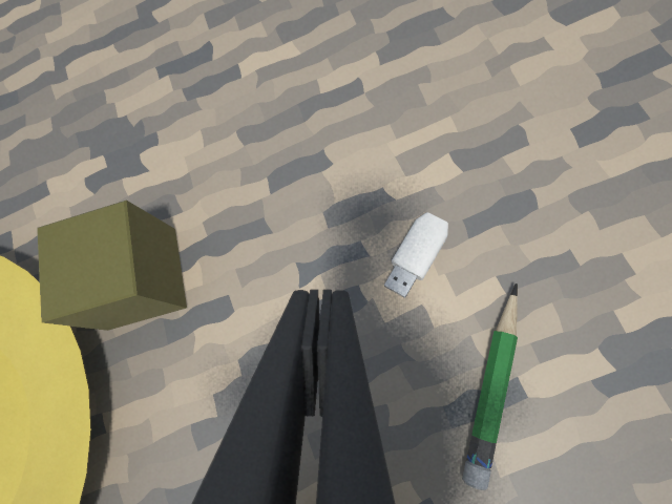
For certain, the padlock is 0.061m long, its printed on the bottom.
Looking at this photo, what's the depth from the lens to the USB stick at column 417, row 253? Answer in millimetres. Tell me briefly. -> Somewhere near 210 millimetres.
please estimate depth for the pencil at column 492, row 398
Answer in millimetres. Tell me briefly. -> 189 millimetres, roughly.
